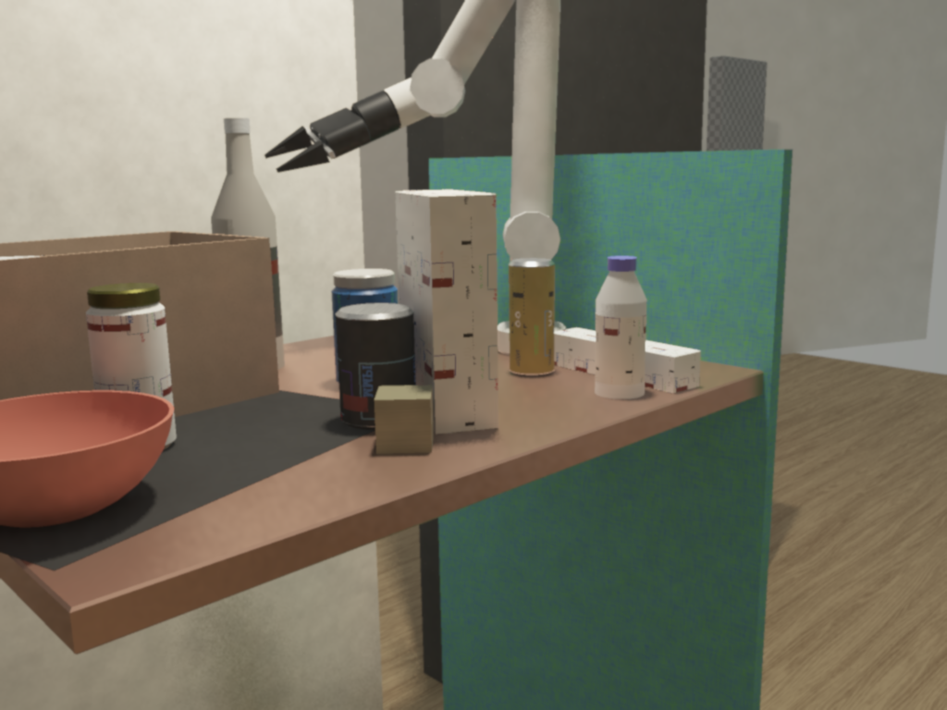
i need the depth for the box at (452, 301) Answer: 31 inches
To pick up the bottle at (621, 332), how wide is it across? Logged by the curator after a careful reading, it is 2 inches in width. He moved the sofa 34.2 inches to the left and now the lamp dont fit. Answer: 2 inches
